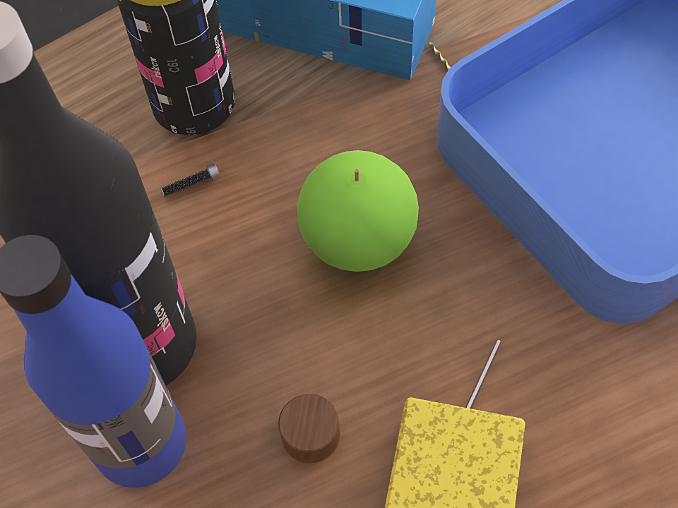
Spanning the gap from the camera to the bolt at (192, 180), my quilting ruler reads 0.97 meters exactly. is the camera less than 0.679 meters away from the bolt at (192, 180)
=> No
